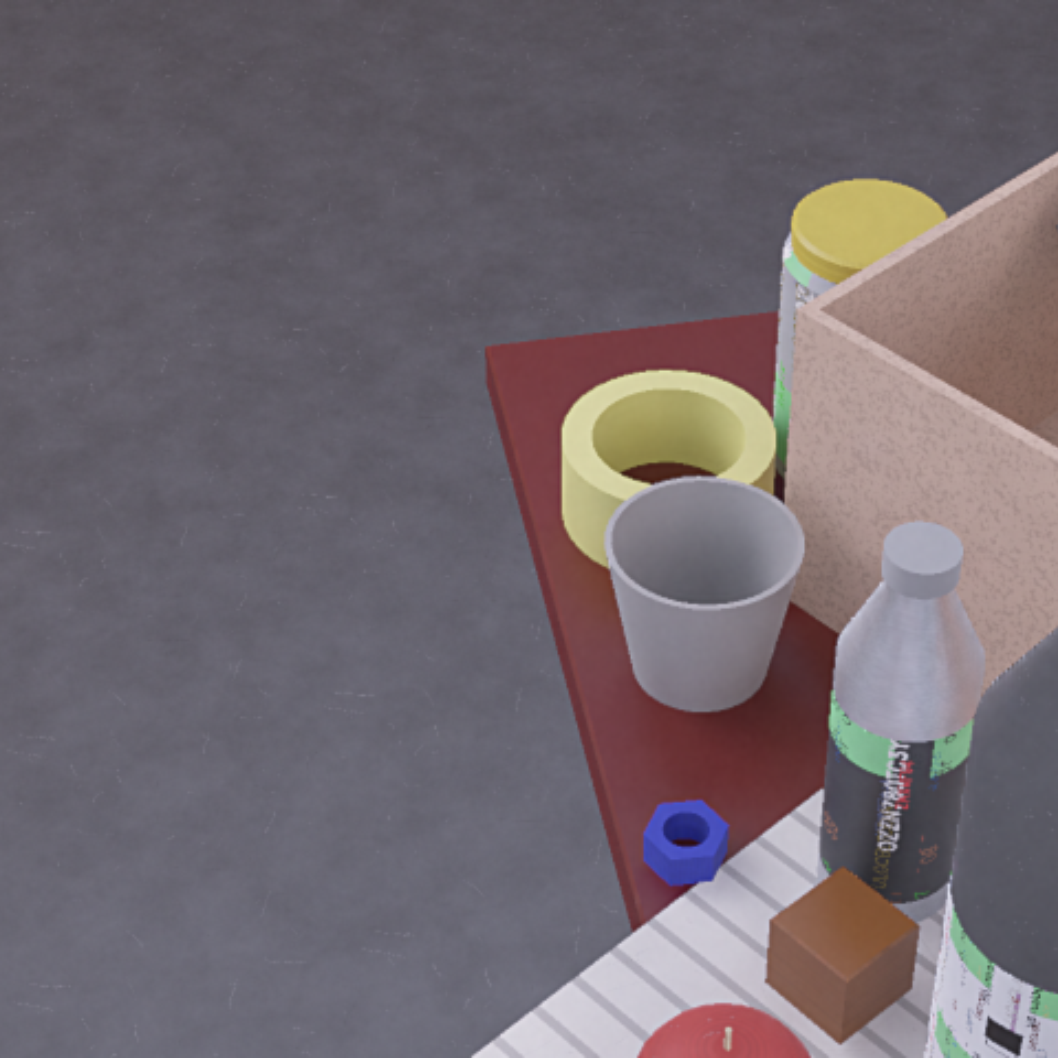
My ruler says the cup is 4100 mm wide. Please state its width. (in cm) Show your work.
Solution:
4100 mm can't be right, so I'll go by the picture.
Depth ≈ 111.0 cm
Edge pixels: (609, 564), (784, 618)
Size in the image = √((784 − 609)² + (618 − 564)²) = 183 px
Focal length ≈ 2460 px
True size = depth × size in the image / focal length = 111.0 × 183 / 2460 = 8.3 cm
